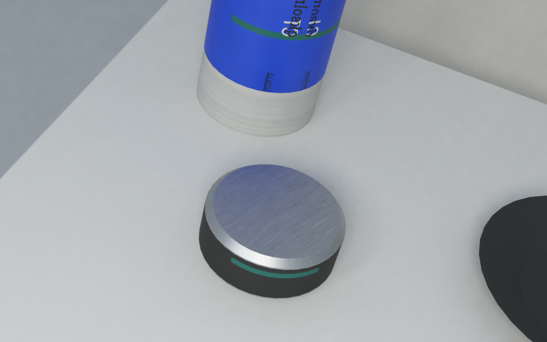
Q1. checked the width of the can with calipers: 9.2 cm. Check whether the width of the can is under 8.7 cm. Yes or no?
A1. No

